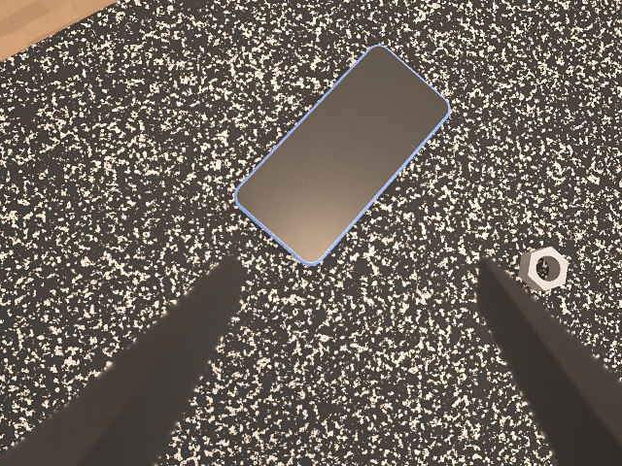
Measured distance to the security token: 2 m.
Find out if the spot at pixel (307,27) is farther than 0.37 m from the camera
no
